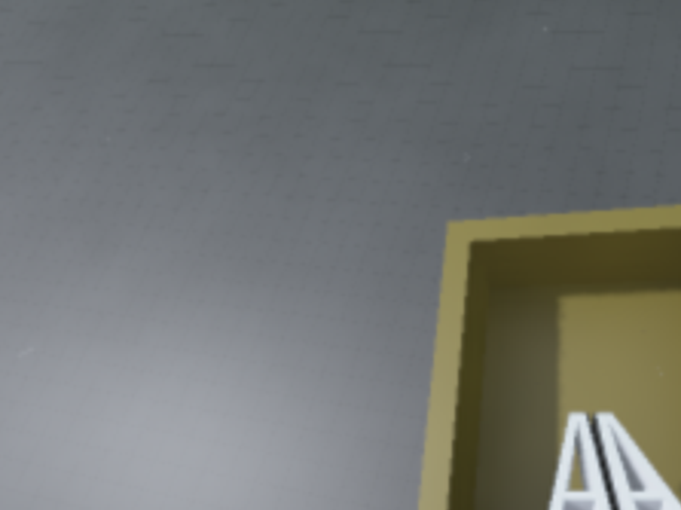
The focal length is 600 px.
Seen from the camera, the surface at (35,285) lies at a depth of 27cm.
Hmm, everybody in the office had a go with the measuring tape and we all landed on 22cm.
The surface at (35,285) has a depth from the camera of 22cm.
